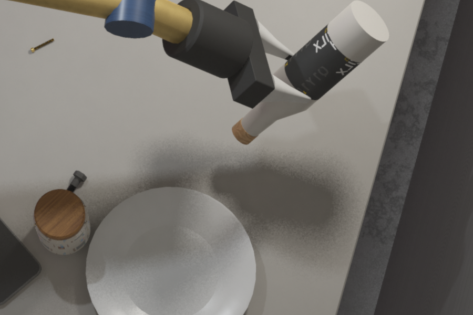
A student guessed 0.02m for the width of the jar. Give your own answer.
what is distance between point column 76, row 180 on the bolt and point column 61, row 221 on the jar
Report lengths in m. 0.11
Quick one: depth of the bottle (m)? 1.57
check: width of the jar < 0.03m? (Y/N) N.
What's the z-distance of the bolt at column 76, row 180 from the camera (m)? 1.72
